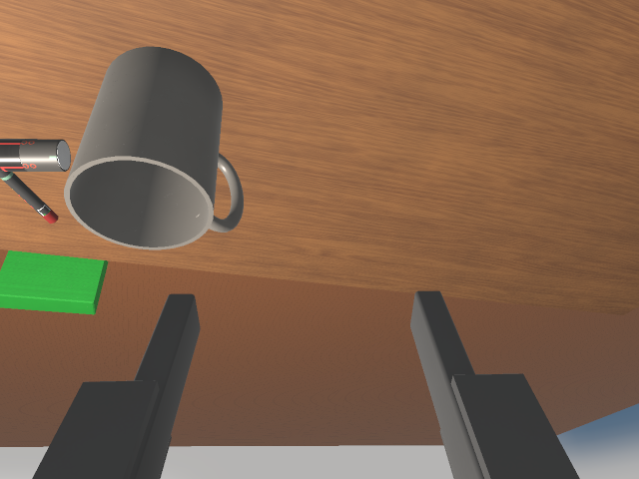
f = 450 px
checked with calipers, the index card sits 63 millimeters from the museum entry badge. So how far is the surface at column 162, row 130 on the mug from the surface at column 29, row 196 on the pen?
Roughly 220 millimeters.
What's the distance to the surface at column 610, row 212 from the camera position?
507 millimeters from the camera.
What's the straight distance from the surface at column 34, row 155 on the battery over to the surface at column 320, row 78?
Somewhere around 231 millimeters.
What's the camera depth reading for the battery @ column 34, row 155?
It's about 354 millimeters away.
